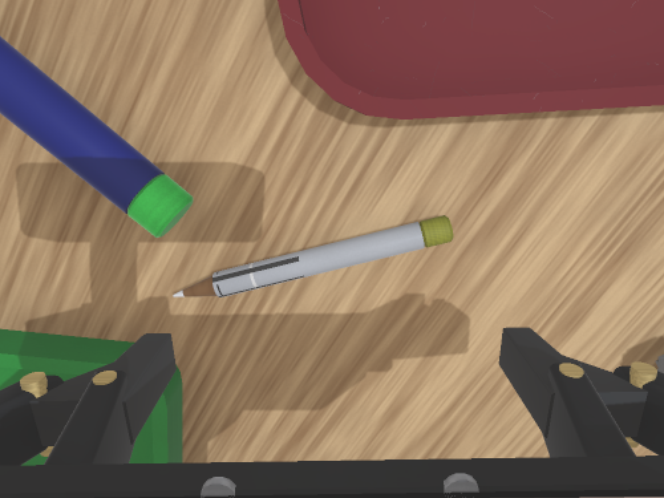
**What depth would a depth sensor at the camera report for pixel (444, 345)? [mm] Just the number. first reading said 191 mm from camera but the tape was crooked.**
174

